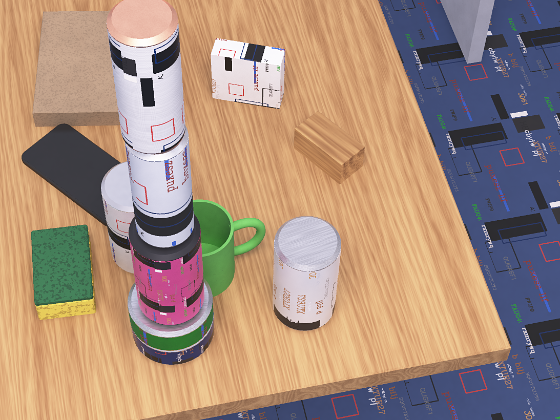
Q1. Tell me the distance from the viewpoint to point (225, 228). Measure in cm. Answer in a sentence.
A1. The camera is 130 cm from point (225, 228).

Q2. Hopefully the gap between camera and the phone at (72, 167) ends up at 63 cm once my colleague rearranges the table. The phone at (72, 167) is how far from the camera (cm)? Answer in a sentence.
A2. It's roughly 139 cm from the lens.

